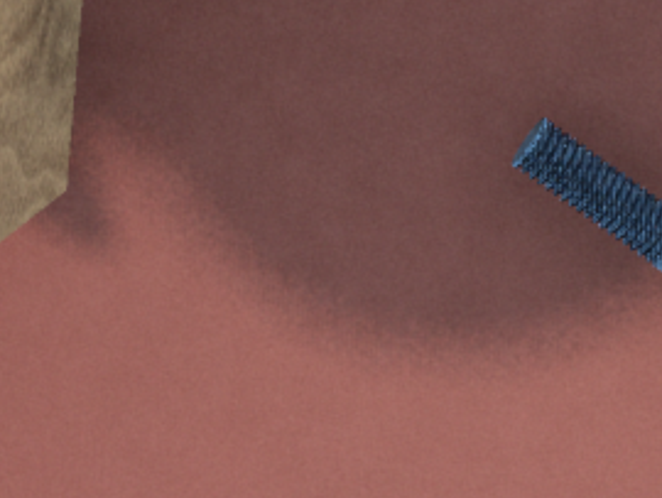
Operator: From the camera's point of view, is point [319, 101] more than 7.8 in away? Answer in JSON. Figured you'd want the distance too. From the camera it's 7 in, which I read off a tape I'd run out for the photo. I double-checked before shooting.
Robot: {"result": false}
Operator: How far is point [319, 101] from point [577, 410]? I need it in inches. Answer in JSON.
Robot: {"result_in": 2.2}
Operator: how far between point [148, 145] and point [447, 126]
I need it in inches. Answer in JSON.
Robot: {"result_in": 1.6}
